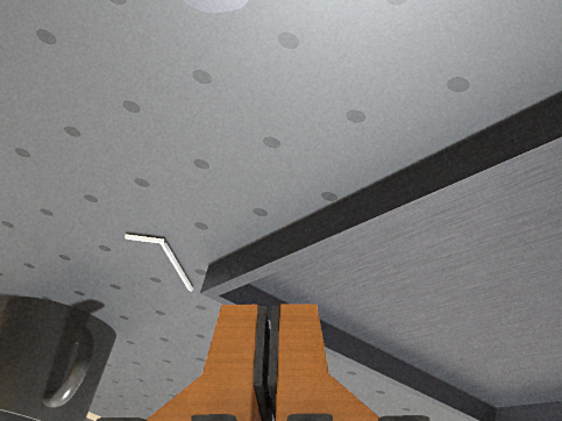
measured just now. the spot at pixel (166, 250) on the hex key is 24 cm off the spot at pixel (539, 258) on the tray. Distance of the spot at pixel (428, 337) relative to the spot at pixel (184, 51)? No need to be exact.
Straight line: 30 cm.
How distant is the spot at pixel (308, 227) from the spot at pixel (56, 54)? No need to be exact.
16 cm
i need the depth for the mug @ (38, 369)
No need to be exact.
That's 58 cm.
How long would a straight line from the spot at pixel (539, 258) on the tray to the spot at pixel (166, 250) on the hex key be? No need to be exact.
No need to estimate: it's 24 cm.
